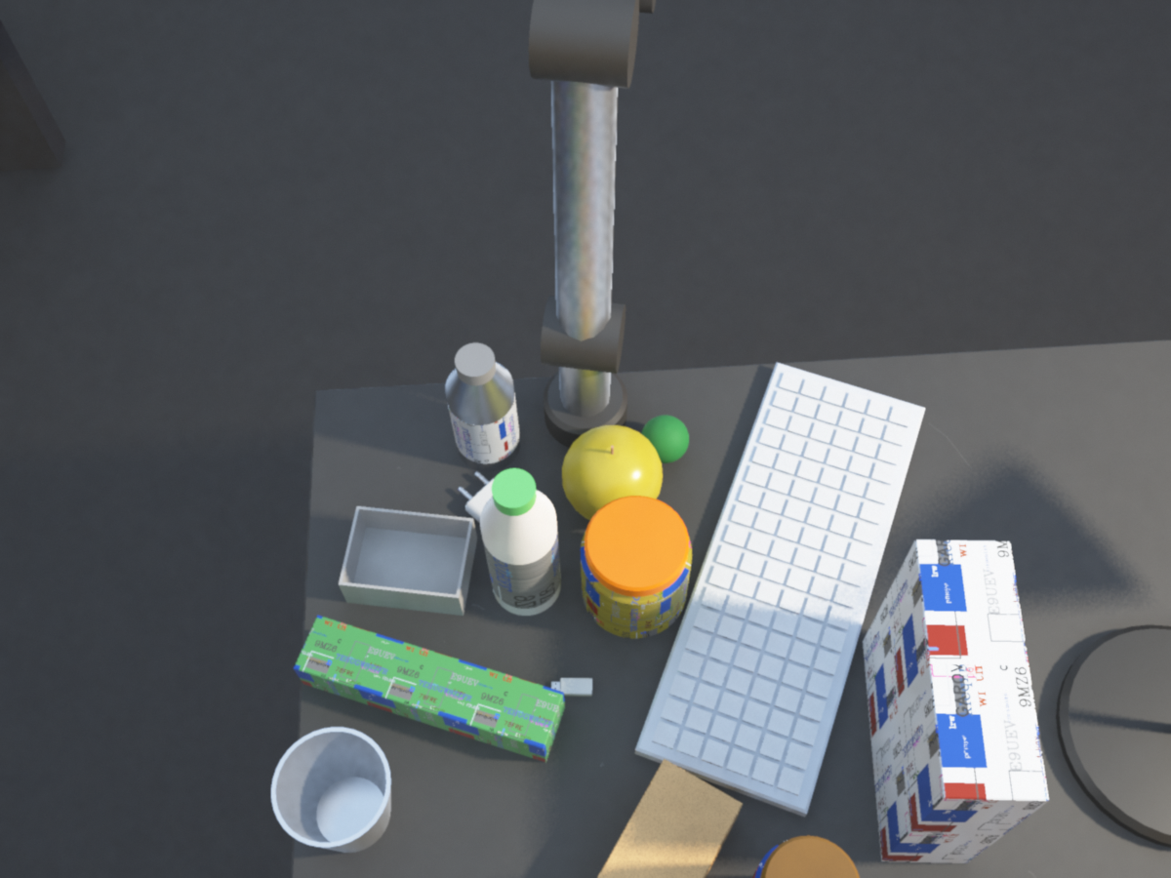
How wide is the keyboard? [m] 0.128 m
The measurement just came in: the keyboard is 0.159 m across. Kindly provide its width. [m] 0.159 m
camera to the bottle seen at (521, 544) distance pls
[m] 1.095 m
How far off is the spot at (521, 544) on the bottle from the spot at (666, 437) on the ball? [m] 0.24 m
